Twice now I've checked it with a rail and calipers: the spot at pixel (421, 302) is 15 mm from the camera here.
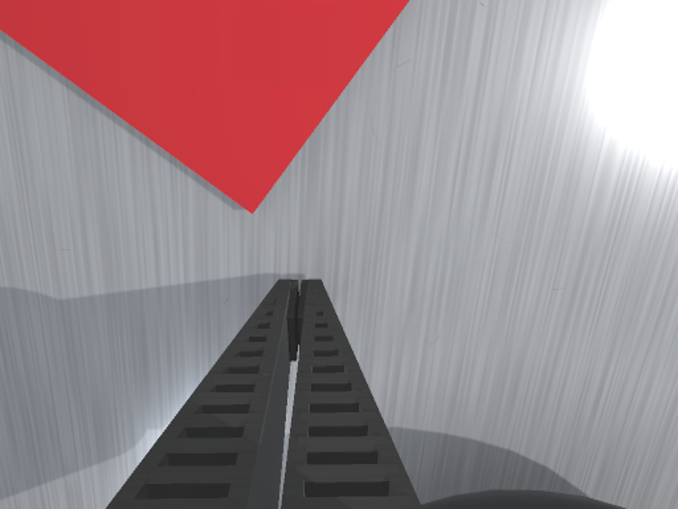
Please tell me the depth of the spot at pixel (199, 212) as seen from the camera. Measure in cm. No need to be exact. 15 cm.
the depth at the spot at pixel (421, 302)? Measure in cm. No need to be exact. That 15 mm doesn't fit this picture. I'd estimate 15 cm.
